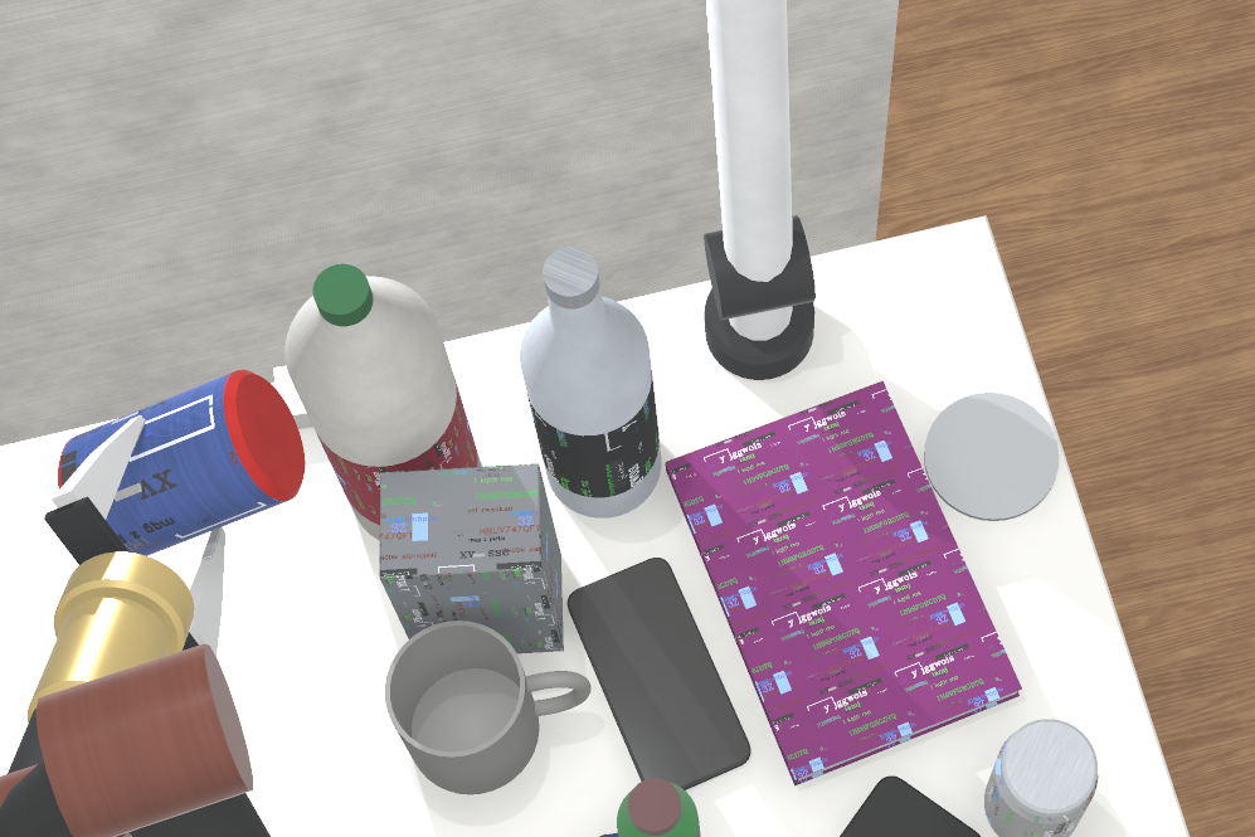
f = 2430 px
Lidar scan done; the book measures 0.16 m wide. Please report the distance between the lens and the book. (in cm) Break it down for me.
Actual span ≈ 16.0 cm, as given
Edge pixels: (729, 625), (952, 534)
Span in the image = √((952 − 729)² + (625 − 534)²) = 241 px
Depth = focal length × actual span / span in the image = 2430 × 16.0 / 241 = 161.3 cm
